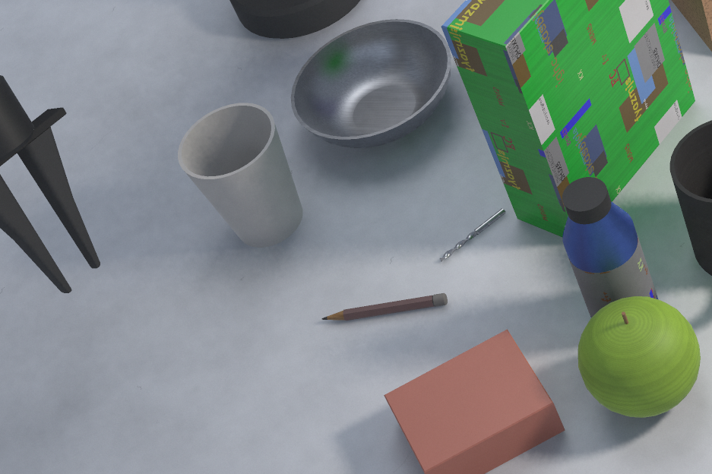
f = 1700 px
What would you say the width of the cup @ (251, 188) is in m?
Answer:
Around 0.07 m
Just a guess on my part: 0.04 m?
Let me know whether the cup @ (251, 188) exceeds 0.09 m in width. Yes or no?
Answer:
No
